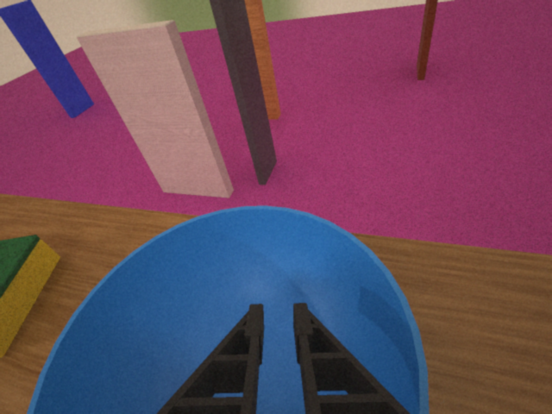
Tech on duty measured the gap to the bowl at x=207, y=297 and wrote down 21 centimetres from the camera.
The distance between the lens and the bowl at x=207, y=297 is 21 centimetres.
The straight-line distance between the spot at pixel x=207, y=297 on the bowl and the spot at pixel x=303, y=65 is 270 centimetres.
